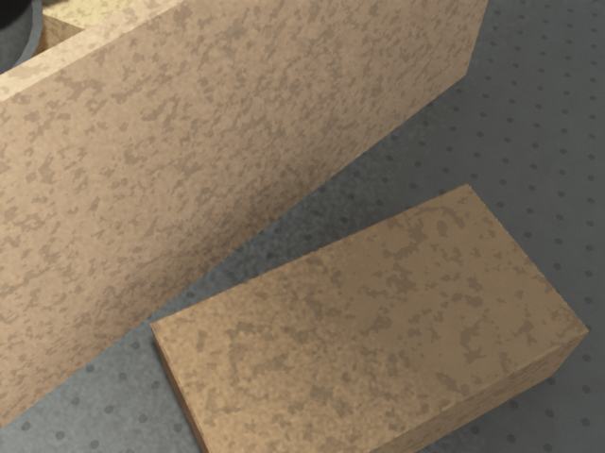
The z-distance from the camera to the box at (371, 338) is 0.21 m.
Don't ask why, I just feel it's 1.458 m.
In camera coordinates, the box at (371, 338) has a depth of 0.21 m.
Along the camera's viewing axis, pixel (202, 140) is 0.208 m out.
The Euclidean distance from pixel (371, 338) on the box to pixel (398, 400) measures 0.02 m.
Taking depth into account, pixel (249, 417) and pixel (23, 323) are 0.07 m apart.
